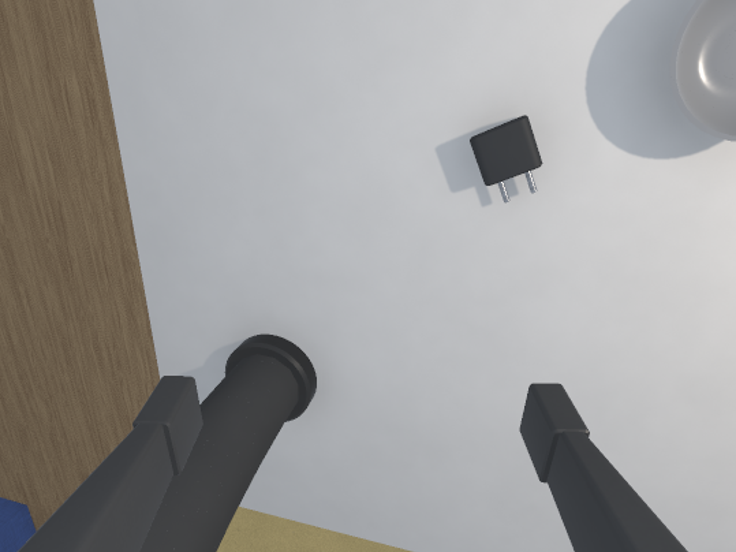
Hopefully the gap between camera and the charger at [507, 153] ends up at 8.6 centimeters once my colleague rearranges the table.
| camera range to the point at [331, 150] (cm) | 36.1 |
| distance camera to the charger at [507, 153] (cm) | 31.1 |
